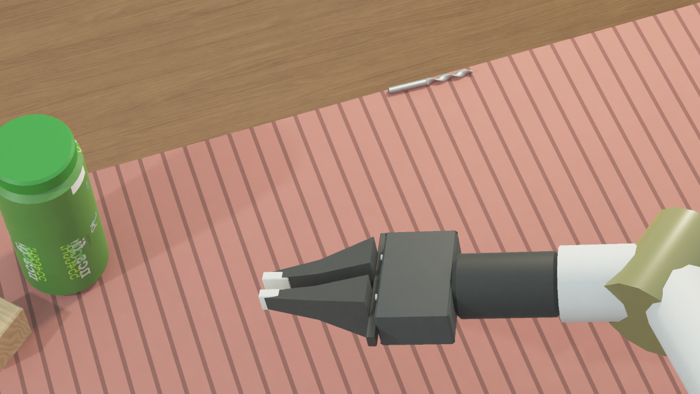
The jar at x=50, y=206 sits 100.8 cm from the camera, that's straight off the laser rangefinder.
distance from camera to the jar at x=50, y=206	100.8 cm
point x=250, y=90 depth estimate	205.7 cm
